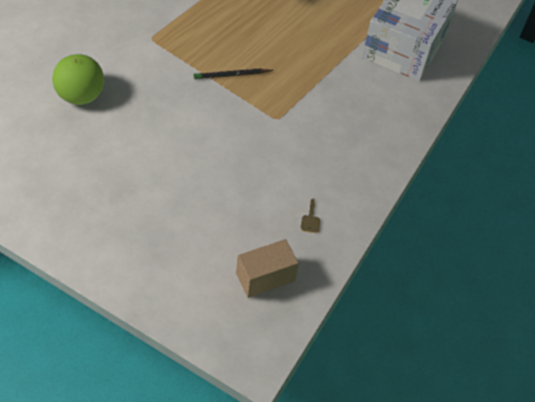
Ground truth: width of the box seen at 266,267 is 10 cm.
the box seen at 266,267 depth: 133.7 cm
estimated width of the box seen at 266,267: 10 cm
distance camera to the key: 147 cm
